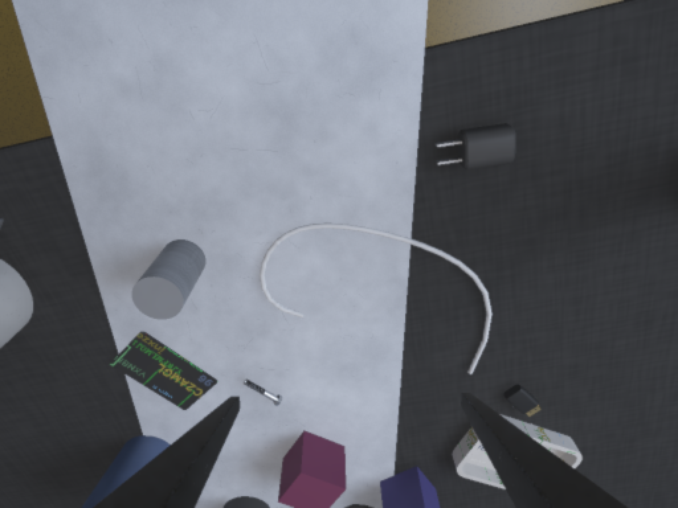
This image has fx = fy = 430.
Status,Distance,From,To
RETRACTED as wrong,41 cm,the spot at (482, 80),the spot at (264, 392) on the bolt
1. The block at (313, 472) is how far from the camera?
40.9 cm
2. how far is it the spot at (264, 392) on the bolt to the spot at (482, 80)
32.5 cm
